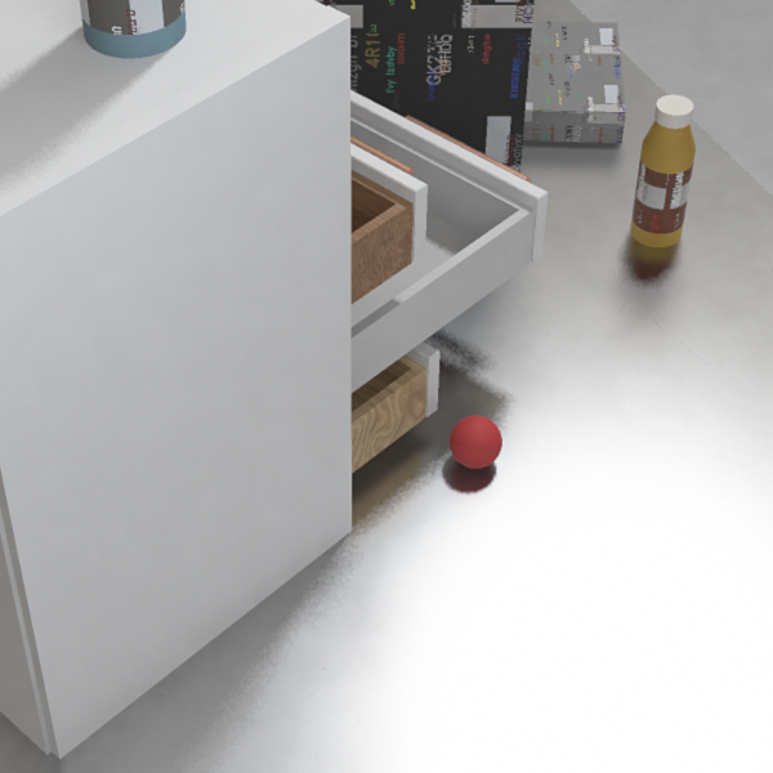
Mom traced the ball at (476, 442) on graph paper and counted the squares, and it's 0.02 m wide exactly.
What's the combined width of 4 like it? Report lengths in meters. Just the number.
0.08
